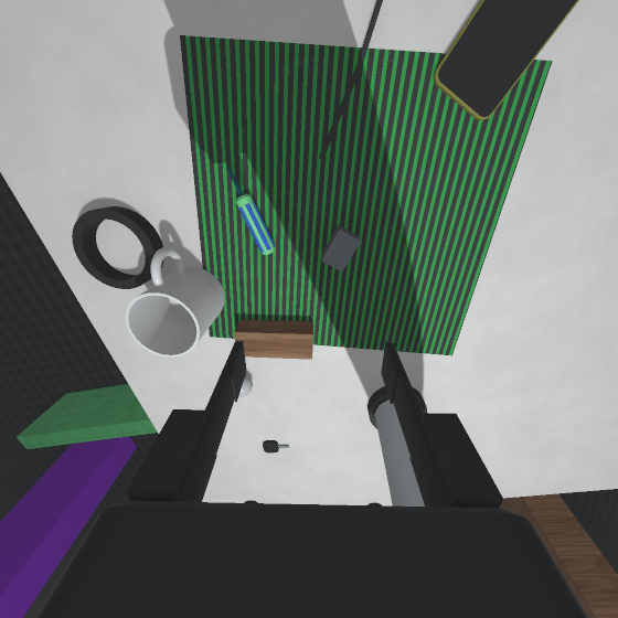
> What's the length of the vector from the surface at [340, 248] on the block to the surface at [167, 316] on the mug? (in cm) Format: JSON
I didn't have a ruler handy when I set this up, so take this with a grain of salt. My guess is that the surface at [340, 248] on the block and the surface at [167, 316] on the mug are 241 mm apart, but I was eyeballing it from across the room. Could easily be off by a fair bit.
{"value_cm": 24.4}
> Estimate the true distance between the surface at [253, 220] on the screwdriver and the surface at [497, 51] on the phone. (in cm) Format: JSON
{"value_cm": 28.3}
